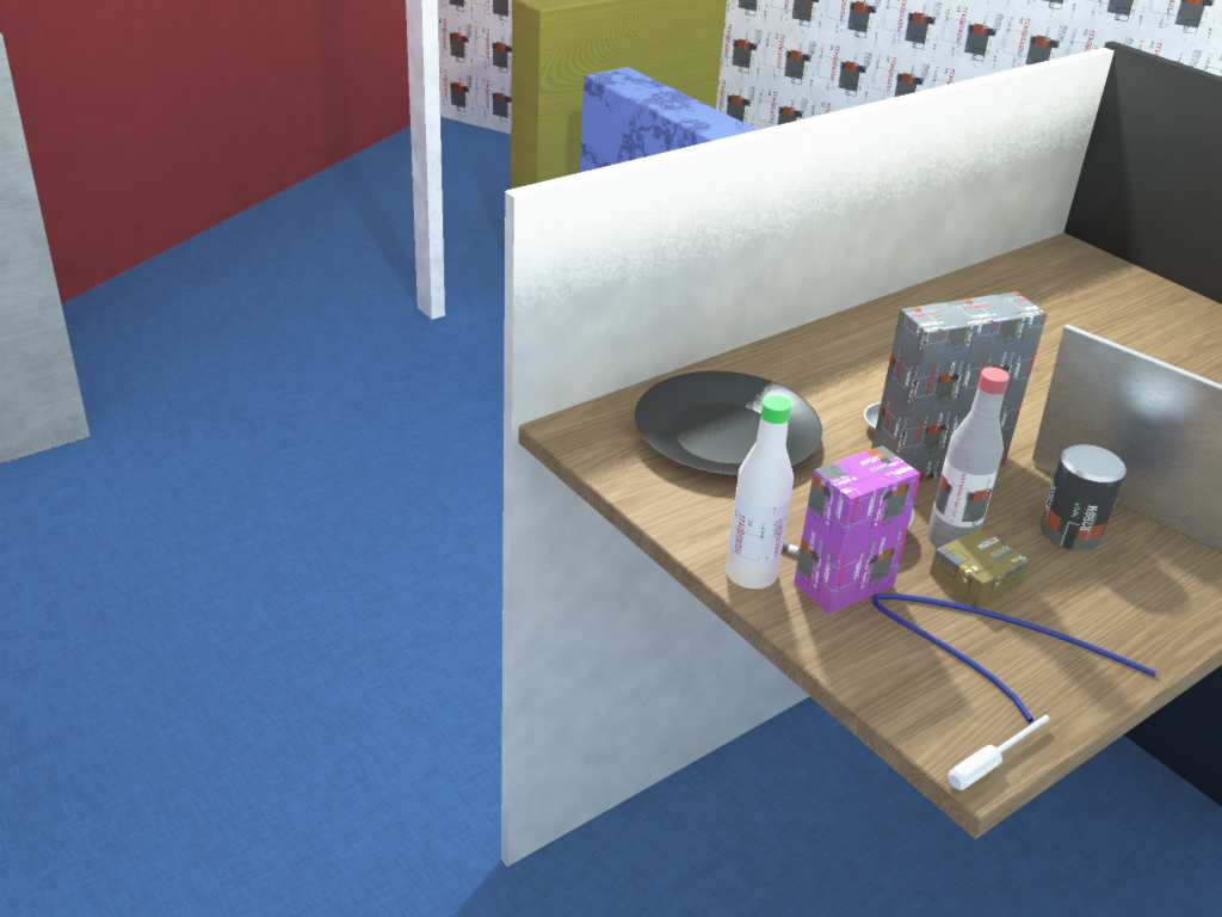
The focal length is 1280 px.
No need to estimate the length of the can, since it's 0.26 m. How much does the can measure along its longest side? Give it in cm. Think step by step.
True span = 26.0 cm (as stated)
Answer: 26.0 cm
